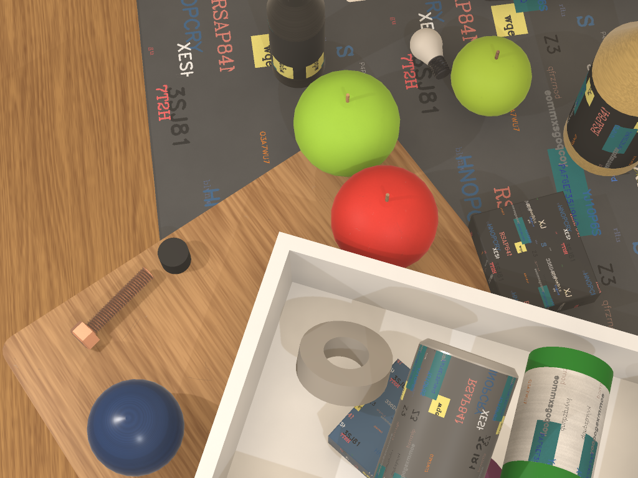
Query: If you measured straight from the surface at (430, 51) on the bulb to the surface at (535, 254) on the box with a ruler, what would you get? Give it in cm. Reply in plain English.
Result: Roughly 18.6 cm in a straight line.
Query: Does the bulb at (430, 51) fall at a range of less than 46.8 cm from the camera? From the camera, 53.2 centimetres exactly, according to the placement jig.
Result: no
